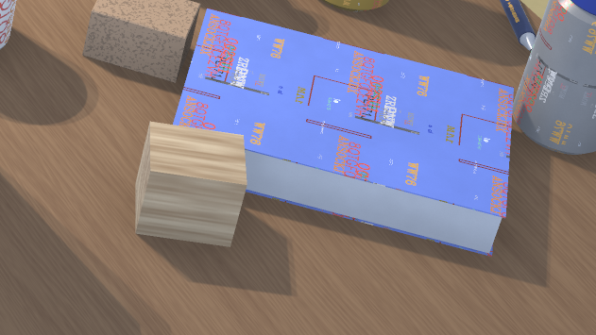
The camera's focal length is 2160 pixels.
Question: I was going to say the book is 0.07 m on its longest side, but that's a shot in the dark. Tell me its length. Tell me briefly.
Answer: Around 0.23 m, longest side.

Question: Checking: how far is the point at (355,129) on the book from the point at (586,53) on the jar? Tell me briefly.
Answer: ~0.17 m

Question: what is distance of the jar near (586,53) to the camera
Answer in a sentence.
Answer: I'd say 1.5 m.

